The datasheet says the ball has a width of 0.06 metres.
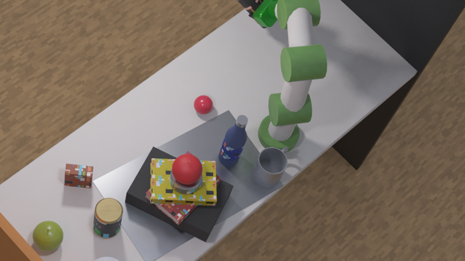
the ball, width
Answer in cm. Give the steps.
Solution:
Actual size ≈ 6.0 cm (your figure)
So the width is 6.0 cm.
